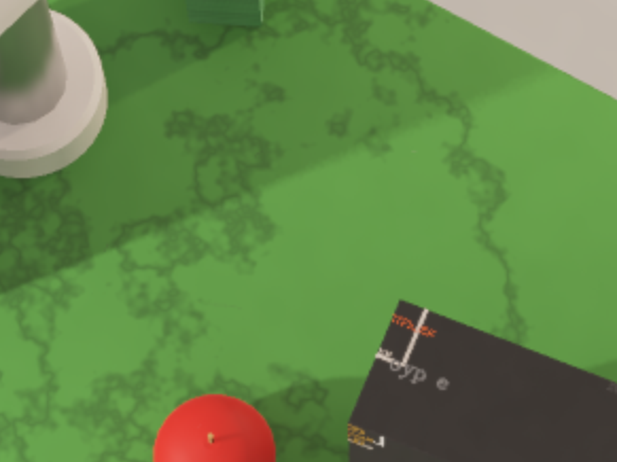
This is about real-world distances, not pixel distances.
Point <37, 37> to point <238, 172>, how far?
0.16 m

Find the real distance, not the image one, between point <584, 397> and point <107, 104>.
0.38 m

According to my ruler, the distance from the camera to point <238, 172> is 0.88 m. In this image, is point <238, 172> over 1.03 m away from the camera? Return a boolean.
false

